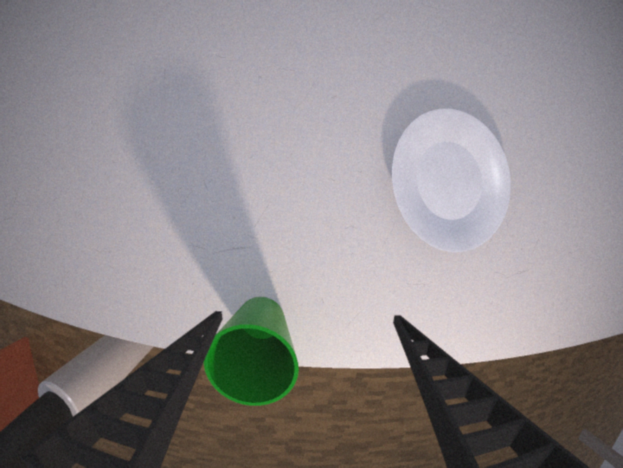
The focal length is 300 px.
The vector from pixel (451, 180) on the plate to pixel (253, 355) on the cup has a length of 28.4 centimeters.
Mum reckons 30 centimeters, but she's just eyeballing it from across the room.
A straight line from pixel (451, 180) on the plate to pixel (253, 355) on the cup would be 28.4 centimeters long.
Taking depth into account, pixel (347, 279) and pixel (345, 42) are 26.9 centimeters apart.
